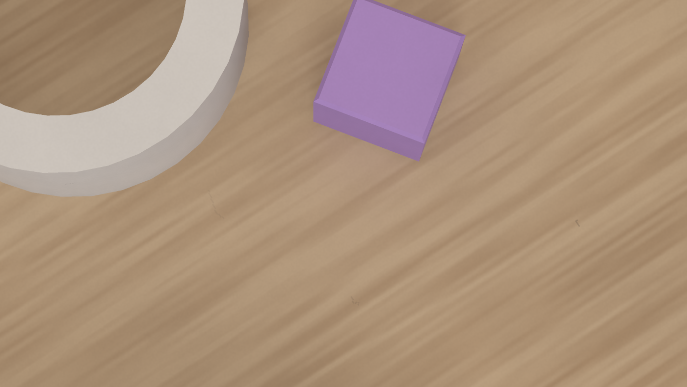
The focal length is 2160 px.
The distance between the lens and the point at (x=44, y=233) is 67 centimetres.
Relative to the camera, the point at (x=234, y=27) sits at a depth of 64 centimetres.
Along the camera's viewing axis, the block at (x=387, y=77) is 65 centimetres out.
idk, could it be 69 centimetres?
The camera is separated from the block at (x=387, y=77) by 65 centimetres.
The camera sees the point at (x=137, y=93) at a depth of 63 centimetres.
